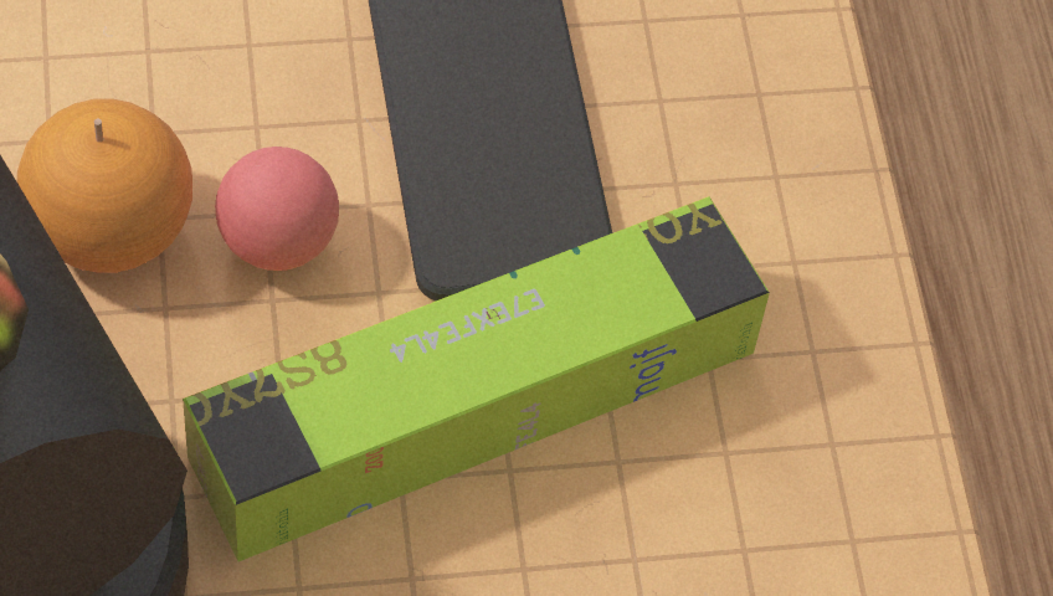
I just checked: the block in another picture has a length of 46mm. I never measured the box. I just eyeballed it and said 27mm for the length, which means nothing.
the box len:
198mm
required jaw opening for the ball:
42mm
